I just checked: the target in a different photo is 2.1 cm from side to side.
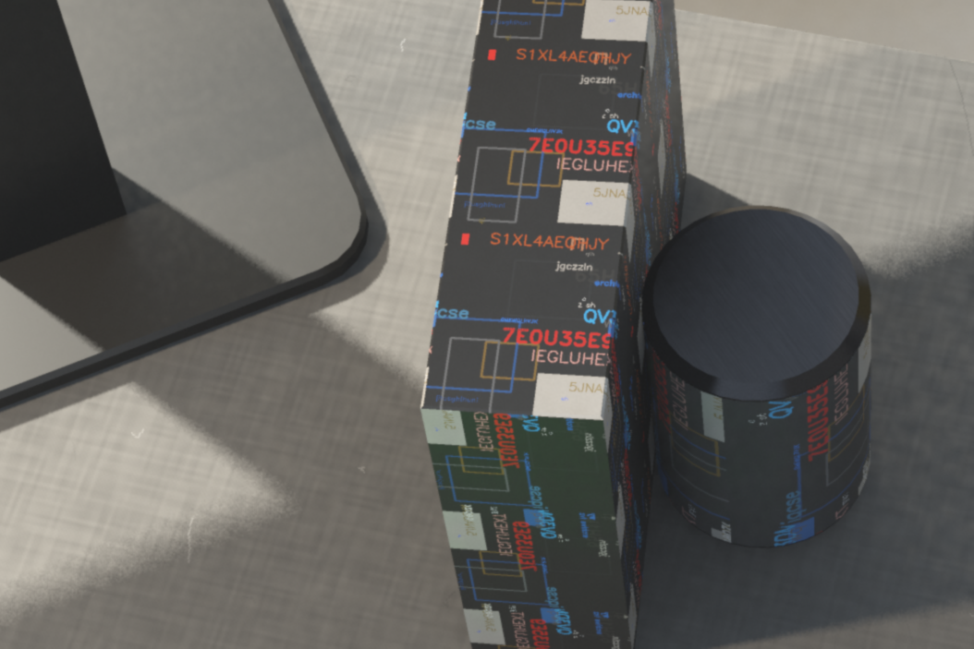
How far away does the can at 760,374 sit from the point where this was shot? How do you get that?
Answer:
True size: about 7.2 cm
Edges: (648, 377), (870, 377)
Size in pixels = 870 - 648 = 222 px
Focal length: about 3510 px
Distance = focal length * true size / size in pixels = 3510 * 7.2 / 222 = 113.8 cm
